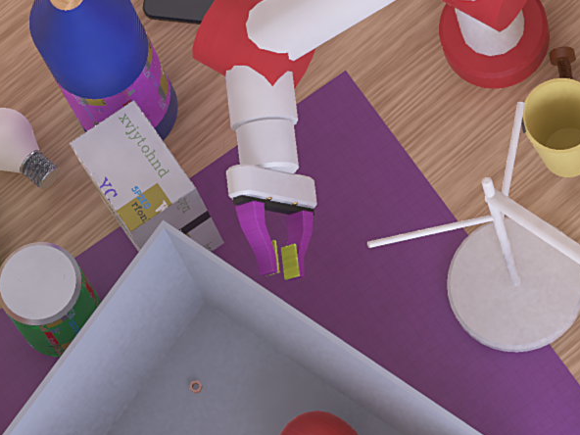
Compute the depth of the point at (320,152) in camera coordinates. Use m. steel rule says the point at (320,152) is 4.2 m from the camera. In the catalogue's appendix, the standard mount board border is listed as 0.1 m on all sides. 4.2 m
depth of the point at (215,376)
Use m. around 4.14 m
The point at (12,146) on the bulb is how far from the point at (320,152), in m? around 0.32 m
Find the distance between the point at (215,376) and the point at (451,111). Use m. around 0.37 m
